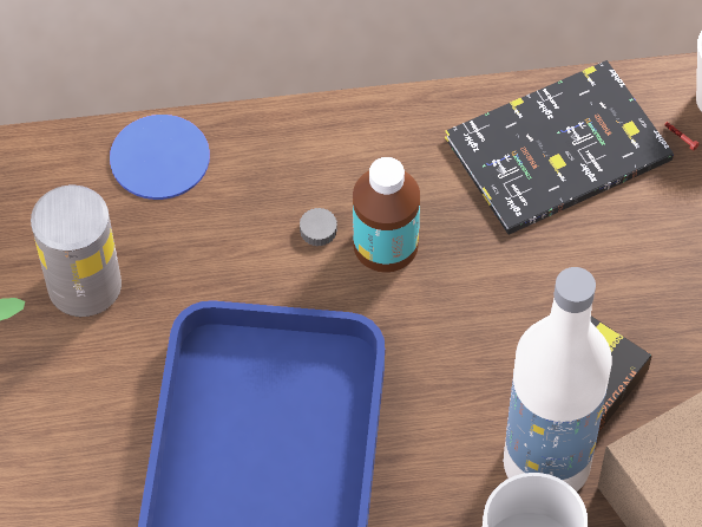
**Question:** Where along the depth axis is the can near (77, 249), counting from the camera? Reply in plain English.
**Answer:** It's 1.85 m away.

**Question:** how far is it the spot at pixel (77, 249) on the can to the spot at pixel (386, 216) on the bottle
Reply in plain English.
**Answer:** About 0.27 m, straight-line.

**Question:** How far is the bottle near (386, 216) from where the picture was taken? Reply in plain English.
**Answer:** It's 1.89 m away.

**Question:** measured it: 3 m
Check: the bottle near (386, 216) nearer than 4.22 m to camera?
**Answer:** Yes

